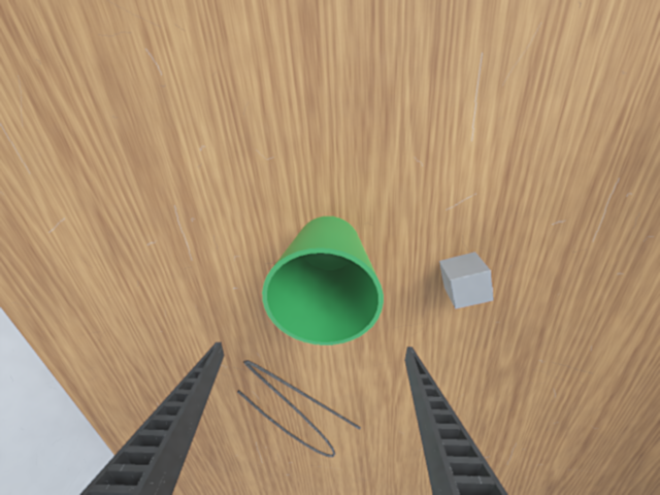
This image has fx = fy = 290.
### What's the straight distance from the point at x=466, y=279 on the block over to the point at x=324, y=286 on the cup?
11.2cm

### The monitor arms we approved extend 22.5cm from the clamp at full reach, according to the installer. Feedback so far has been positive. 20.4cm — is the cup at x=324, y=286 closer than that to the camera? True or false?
false

